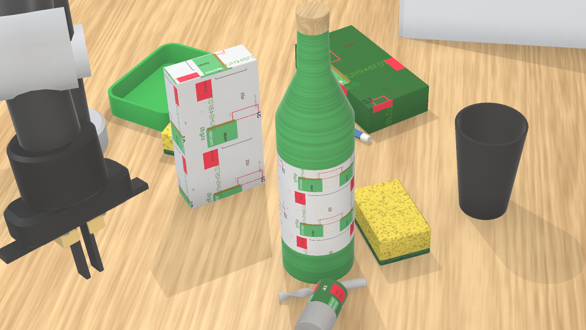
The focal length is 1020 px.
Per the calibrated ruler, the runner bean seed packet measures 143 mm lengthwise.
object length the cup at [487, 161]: 128 mm
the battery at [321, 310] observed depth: 970 mm
